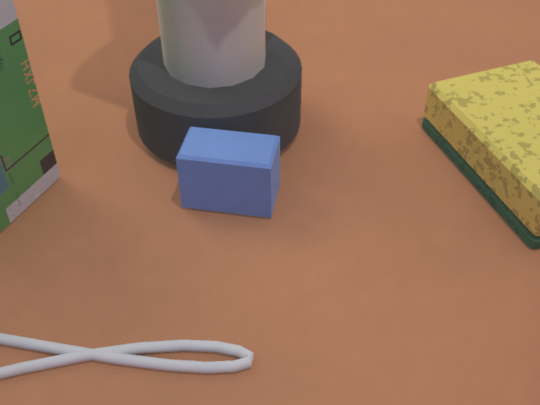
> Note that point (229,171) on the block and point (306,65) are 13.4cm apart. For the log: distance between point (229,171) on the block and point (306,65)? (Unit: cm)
13.4cm.
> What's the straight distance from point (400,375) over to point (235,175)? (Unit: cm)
10.6cm.
